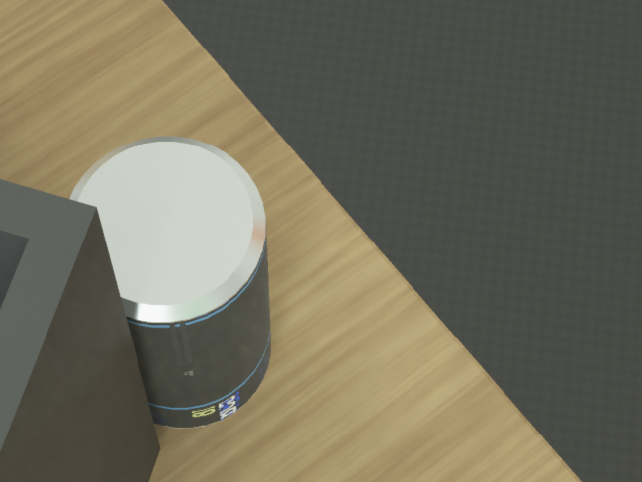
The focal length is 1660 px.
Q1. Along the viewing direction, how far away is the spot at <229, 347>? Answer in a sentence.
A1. The spot at <229, 347> sits about 566 mm away.

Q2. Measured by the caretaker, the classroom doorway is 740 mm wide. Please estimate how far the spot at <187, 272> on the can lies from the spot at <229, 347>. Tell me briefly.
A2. roughly 49 mm

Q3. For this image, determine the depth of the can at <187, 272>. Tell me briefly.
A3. 526 mm or so.

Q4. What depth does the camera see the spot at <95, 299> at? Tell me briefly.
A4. Depth: 455 mm.

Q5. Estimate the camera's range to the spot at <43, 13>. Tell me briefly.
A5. 705 mm from the camera.

